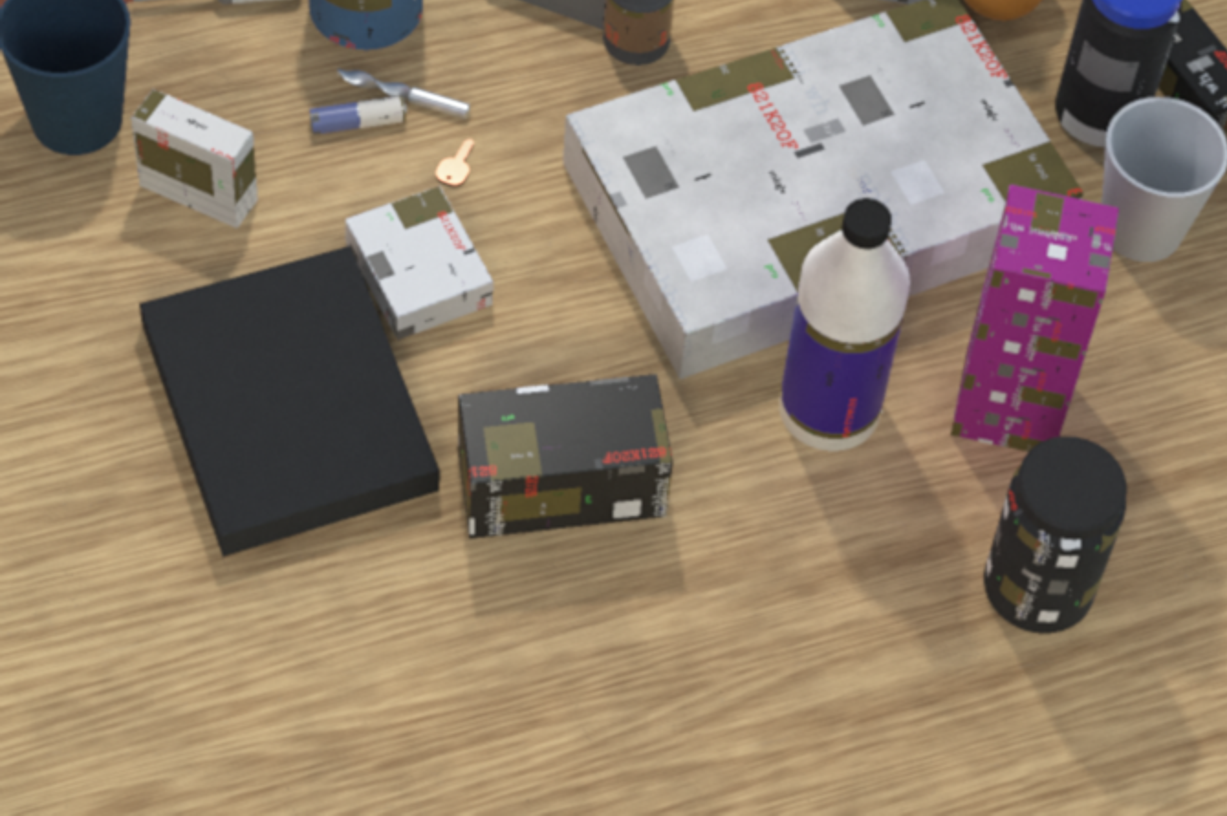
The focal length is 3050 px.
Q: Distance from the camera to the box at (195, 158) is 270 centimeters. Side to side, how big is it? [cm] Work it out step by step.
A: Depth = 270.0 cm, as given
Opposite edges: (132, 131), (254, 184)
Size in pixels = √((254 − 132)² + (184 − 131)²) = 133 px
Physical size = depth × size in pixels / focal length = 270.0 × 133 / 3050 = 11.8 cm
